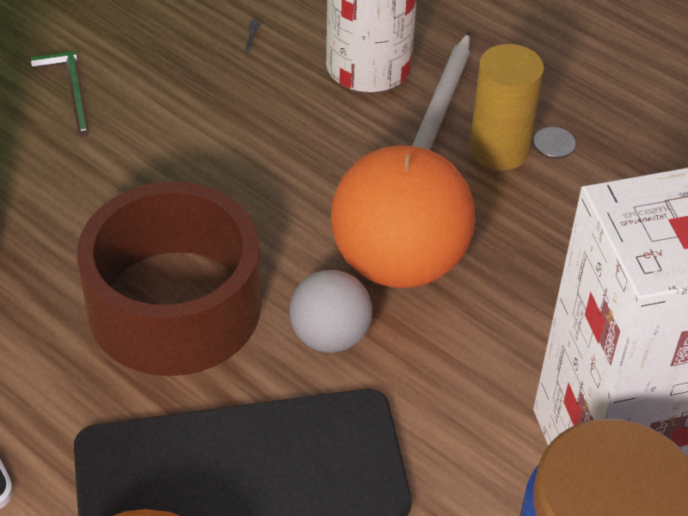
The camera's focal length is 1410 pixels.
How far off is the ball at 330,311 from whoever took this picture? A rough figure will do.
around 71 cm
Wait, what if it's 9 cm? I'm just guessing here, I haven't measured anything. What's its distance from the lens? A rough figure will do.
around 71 cm
